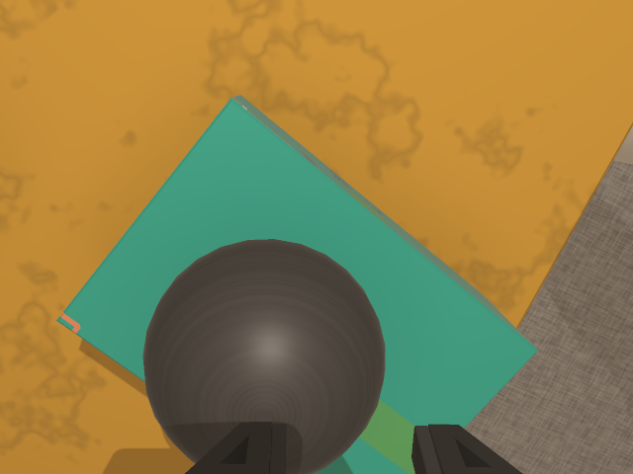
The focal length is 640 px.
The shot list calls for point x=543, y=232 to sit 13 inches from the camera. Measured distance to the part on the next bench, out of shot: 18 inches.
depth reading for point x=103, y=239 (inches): 10.5
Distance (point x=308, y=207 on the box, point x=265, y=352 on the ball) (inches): 2.7
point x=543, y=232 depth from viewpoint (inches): 11
